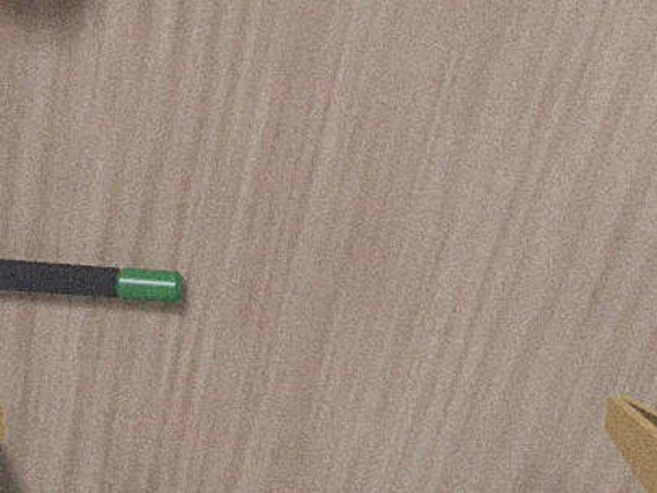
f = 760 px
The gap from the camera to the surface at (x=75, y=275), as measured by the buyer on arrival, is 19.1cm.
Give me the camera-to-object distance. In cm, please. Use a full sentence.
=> The camera is separated from the surface at (x=75, y=275) by 19.1cm.
